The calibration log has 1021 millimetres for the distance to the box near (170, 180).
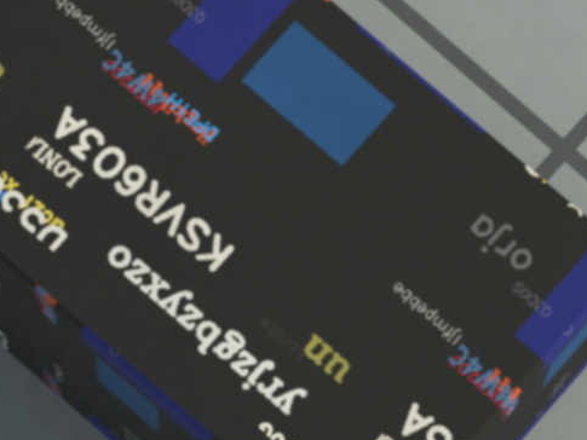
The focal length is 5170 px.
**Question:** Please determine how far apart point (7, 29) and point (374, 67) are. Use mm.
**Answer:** Approx. 73 millimetres

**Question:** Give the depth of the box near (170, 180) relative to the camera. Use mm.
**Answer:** 1021 millimetres

